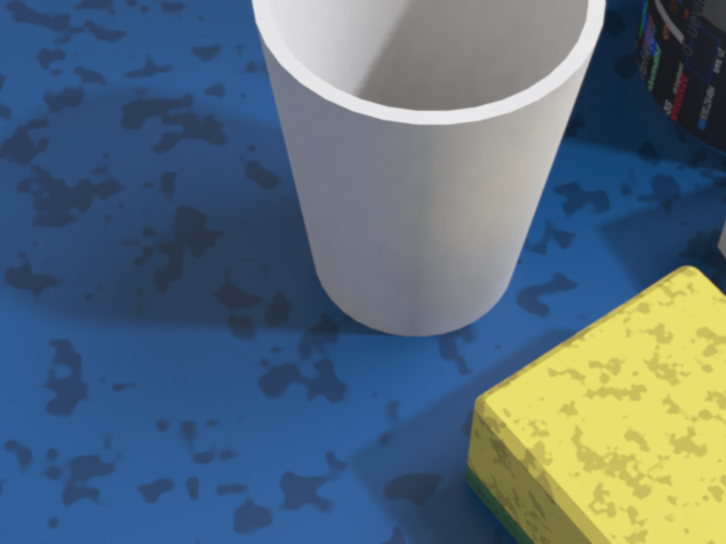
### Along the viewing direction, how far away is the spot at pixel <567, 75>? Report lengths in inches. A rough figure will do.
11 inches

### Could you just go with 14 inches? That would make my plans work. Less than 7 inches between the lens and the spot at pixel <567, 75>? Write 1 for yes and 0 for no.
0

